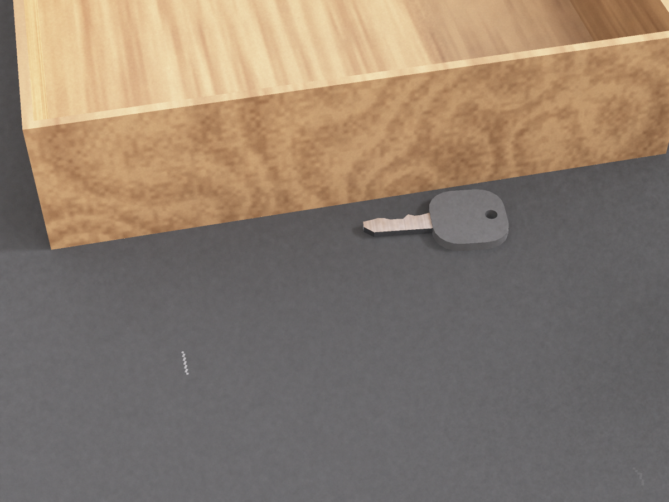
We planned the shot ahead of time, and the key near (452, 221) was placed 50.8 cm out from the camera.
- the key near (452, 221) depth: 50.8 cm
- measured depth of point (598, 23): 58.2 cm
